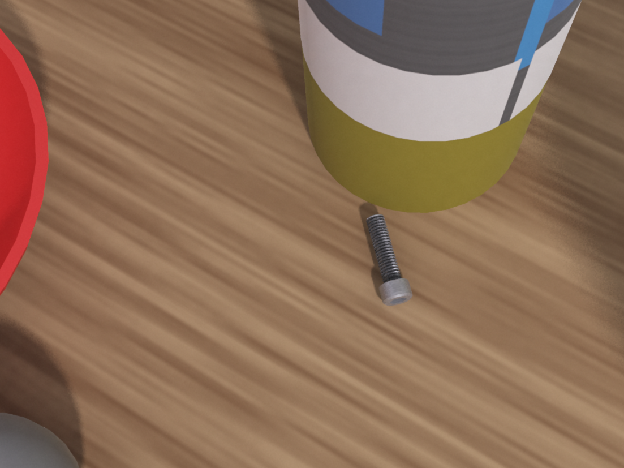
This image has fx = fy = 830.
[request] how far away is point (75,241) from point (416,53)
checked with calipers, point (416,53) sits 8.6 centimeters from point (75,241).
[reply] 8.6 centimeters.
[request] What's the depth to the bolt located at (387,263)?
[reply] Approx. 16 centimeters.
